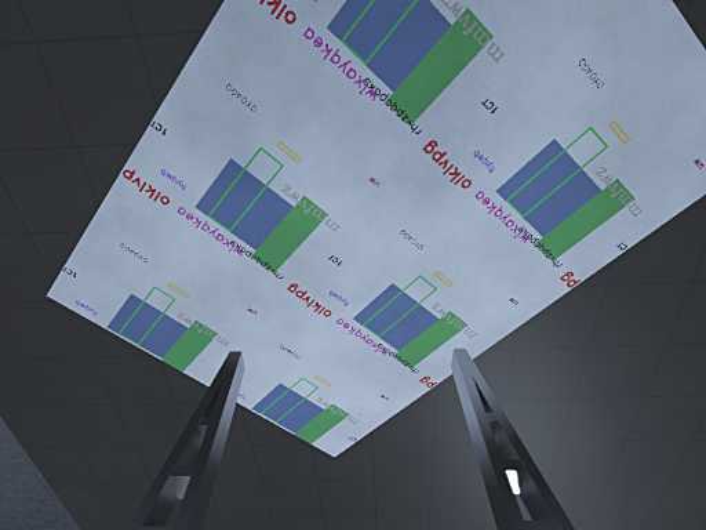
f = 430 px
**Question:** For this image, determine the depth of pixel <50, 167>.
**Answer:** about 0.203 metres

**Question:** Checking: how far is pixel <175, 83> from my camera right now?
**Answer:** about 0.182 metres

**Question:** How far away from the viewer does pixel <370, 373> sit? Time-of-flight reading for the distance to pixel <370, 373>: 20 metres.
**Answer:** 20 metres can't be right. It looks like about 0.265 metres.

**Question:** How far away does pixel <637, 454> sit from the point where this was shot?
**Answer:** about 0.298 metres

